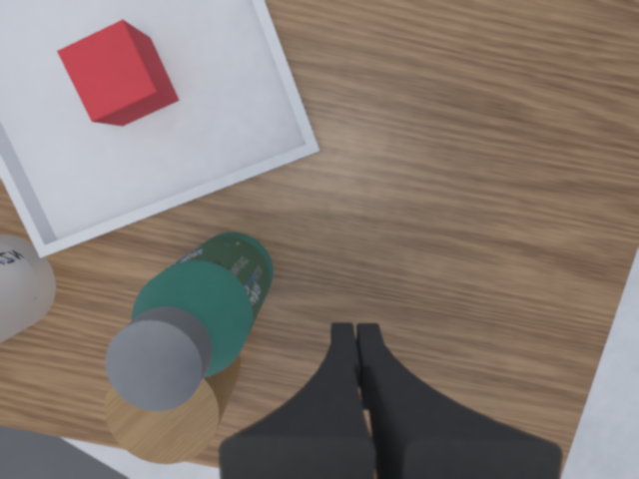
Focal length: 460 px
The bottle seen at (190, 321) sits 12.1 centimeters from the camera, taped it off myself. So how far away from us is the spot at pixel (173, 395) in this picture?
11.8 centimeters
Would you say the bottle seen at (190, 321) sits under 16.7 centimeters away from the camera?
yes
